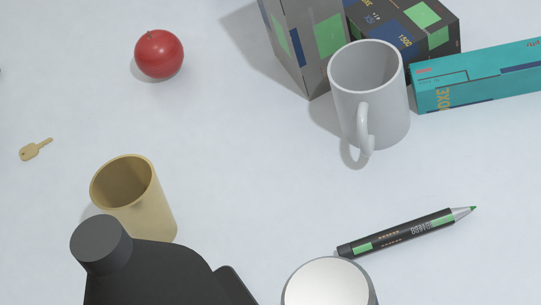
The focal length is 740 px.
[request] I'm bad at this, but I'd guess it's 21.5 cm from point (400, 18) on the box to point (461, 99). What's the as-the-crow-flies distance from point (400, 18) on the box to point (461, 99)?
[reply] around 11.4 cm
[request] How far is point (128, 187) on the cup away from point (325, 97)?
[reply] around 24.8 cm
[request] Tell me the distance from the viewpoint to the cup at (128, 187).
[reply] around 76.4 cm
